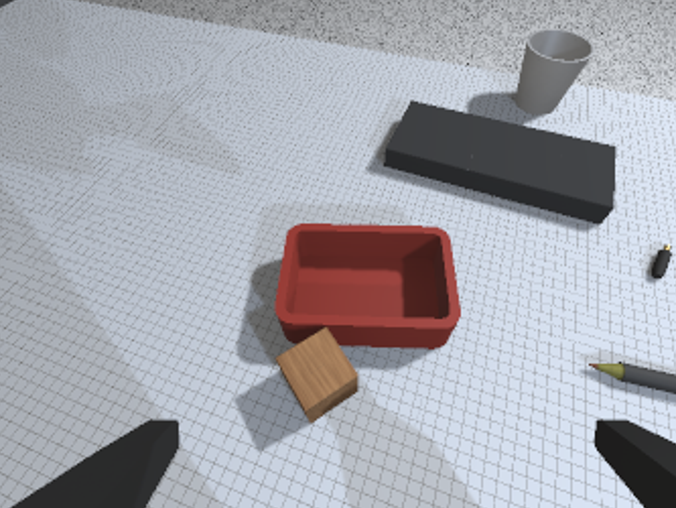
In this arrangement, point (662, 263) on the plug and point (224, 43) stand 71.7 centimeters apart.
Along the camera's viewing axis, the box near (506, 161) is 44.4 centimeters out.
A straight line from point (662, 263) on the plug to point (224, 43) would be 71.7 centimeters long.
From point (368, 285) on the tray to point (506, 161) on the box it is 22.6 centimeters.
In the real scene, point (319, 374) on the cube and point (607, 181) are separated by 38.2 centimeters, point to point.
